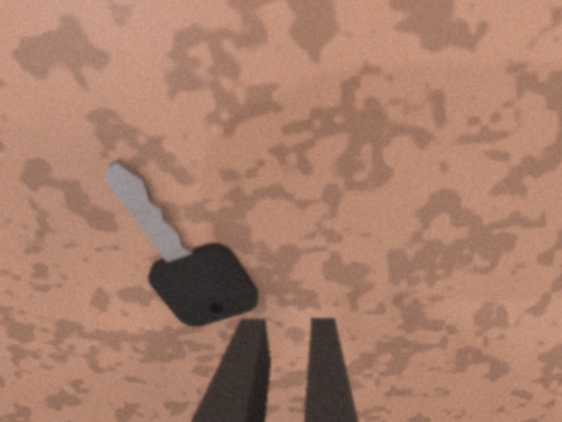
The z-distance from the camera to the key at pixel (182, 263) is 14.8cm.
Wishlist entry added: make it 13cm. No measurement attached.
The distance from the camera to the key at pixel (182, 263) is 14.8cm.
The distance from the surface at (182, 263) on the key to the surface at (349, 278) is 4.6cm.
